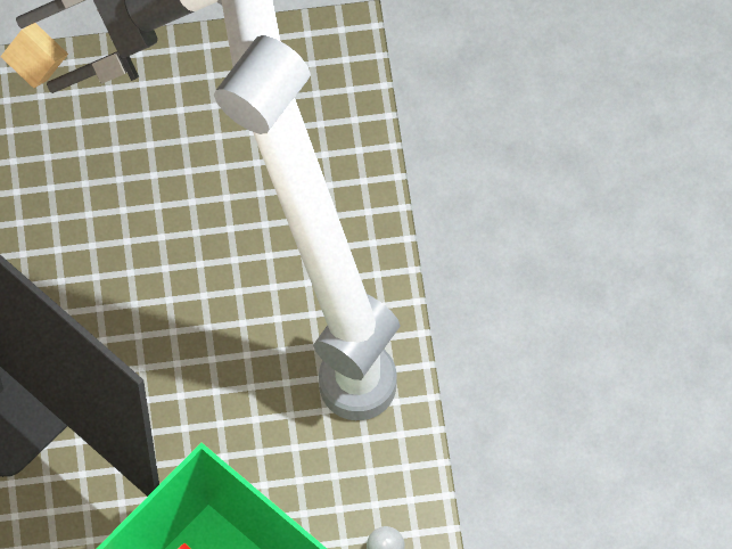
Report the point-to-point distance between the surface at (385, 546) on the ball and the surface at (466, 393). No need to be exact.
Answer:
1.1 m
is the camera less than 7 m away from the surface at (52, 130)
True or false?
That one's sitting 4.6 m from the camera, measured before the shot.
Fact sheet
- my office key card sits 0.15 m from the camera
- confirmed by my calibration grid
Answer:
True
